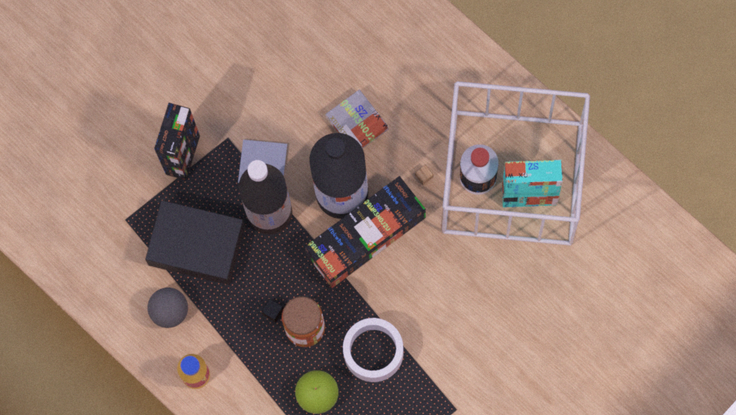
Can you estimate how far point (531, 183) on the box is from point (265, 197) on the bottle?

About 0.43 m.

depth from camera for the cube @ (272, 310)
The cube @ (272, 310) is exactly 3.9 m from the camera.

3.9 m.

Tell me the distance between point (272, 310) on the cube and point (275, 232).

About 0.13 m.

